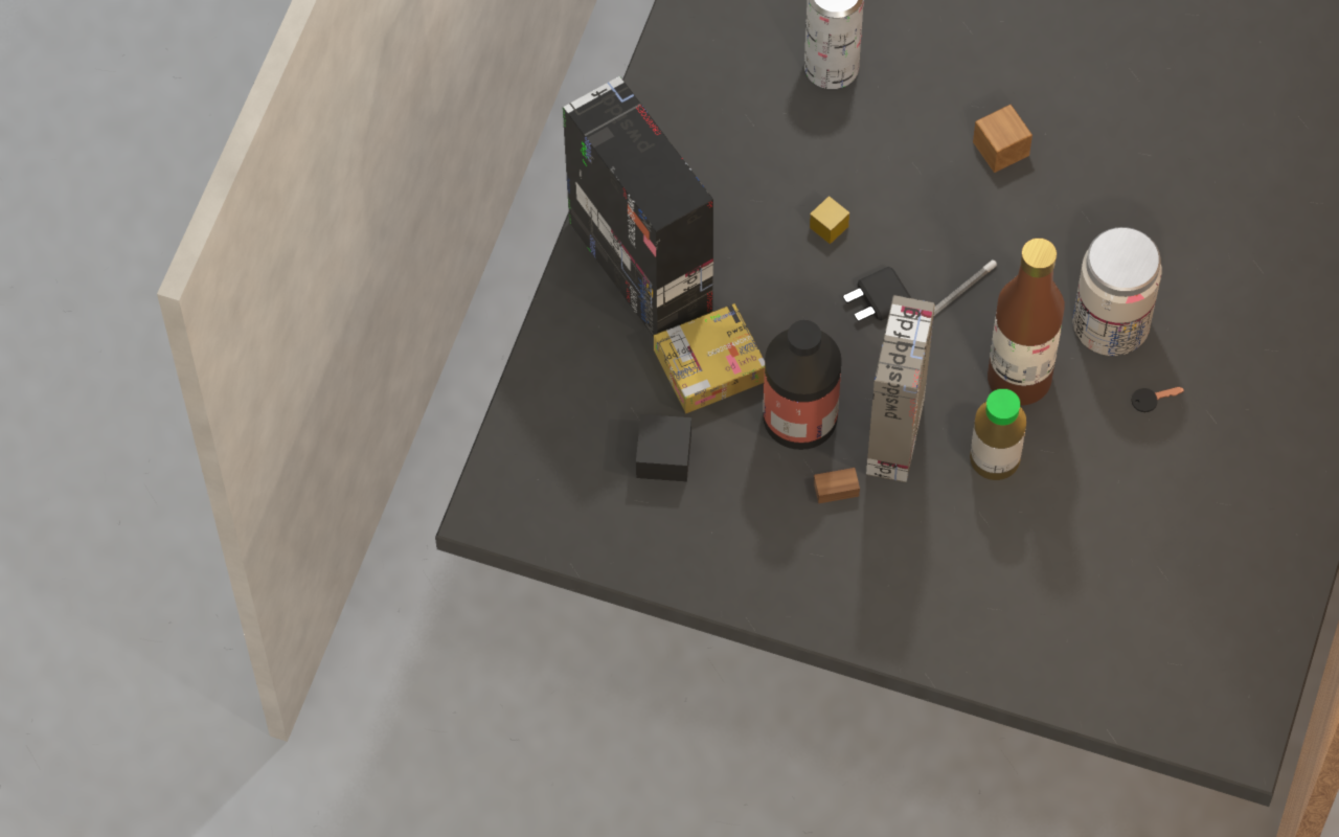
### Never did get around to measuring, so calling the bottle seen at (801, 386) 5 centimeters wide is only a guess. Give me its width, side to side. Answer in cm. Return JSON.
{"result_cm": 7}

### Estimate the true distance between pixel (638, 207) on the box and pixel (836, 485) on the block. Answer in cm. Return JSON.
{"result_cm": 32}

